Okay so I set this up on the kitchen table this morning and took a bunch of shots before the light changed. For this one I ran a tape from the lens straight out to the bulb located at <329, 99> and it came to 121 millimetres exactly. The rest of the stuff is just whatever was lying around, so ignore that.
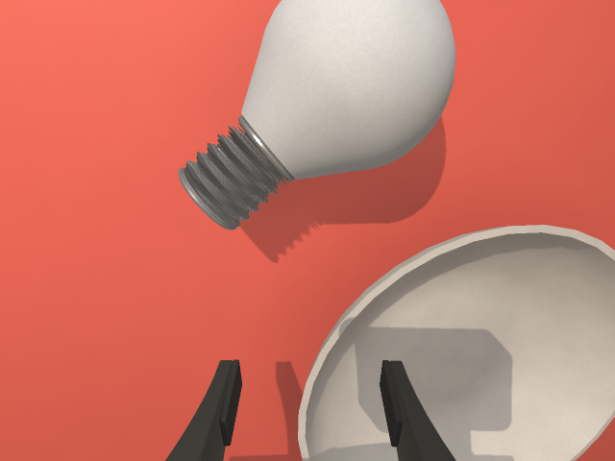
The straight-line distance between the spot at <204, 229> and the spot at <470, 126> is 166 millimetres.
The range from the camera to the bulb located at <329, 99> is 121 millimetres.
